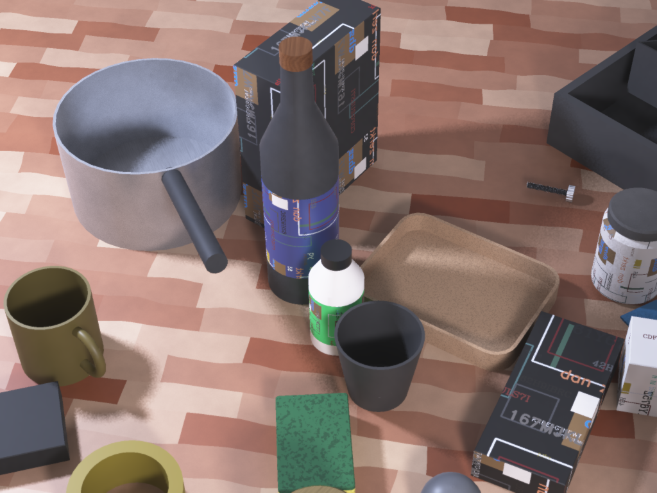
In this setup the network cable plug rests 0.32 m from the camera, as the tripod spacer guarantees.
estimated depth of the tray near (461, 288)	1.25 m
